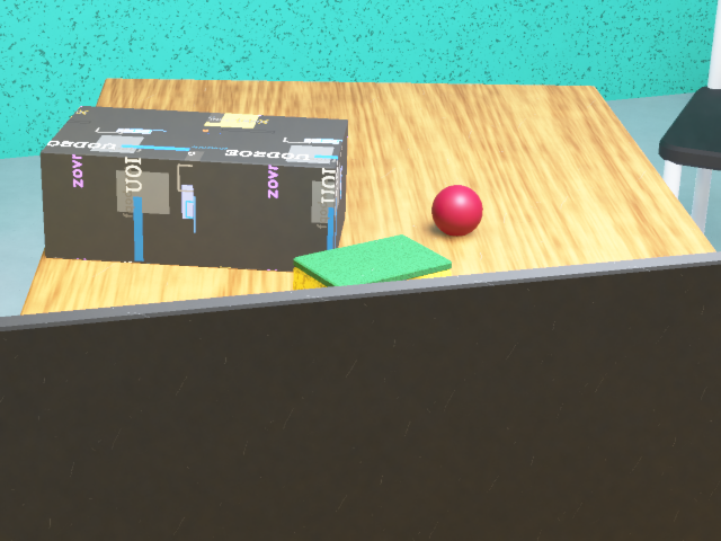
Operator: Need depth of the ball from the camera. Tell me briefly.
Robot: 45.1 in, roughly.
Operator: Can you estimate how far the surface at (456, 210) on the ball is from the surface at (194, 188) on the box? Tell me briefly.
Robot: 8.1 in or so.
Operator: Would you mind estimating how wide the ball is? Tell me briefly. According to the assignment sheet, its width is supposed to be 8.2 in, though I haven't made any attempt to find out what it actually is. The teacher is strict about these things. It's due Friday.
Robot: I'd estimate 1.5 in.
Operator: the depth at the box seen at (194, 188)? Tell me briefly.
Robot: About 42.2 in from the camera.
